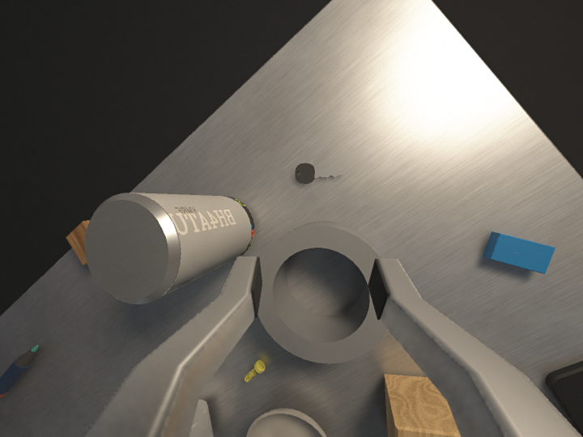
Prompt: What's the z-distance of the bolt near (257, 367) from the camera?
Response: Somewhere near 25 cm.

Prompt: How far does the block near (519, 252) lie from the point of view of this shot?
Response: I'd say 19.2 cm.

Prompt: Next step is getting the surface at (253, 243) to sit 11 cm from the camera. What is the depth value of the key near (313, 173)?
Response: The depth is 23.2 cm.

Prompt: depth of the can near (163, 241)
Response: It's about 13.4 cm away.

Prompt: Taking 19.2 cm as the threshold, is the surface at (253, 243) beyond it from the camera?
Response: Yes

